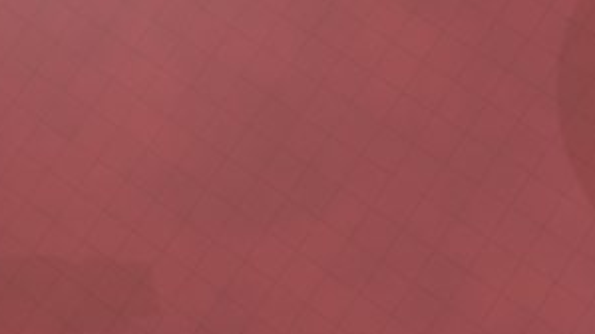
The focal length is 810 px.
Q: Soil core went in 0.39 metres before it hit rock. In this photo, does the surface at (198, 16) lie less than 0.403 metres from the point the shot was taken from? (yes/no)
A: Yes
